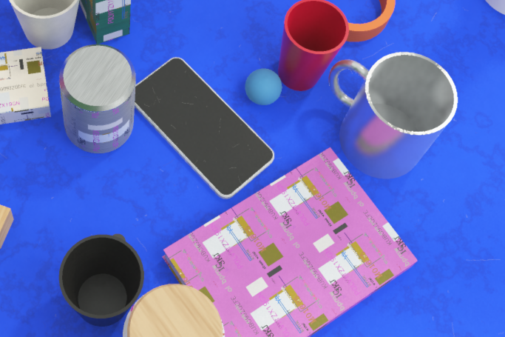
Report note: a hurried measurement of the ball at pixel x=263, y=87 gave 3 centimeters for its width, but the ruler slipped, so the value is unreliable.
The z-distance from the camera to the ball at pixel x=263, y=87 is 96 centimeters.
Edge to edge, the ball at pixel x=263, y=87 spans 4 centimeters.
